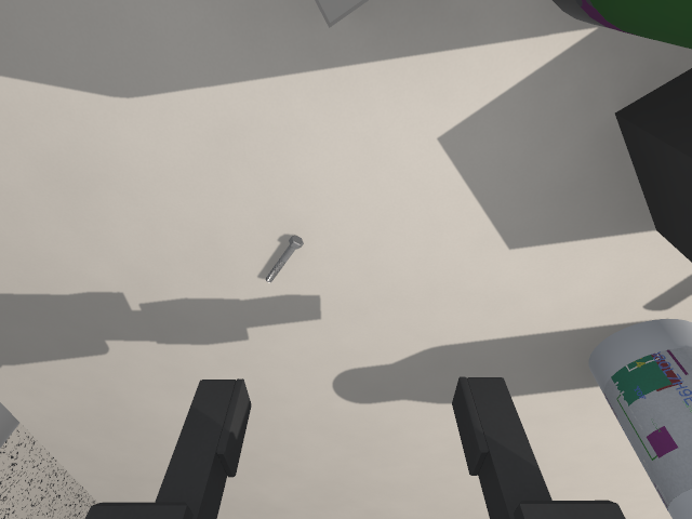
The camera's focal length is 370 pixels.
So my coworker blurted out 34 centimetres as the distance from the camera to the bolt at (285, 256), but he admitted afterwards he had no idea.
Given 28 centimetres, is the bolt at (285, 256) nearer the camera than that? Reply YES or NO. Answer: YES
